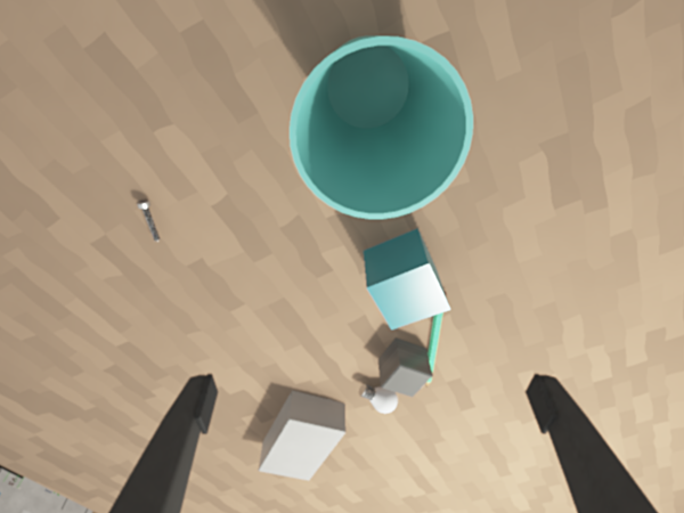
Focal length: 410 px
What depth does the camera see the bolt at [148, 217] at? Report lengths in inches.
12.7
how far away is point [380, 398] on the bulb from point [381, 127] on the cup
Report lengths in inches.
11.3
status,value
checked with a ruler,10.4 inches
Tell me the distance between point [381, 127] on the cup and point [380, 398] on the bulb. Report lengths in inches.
10.4
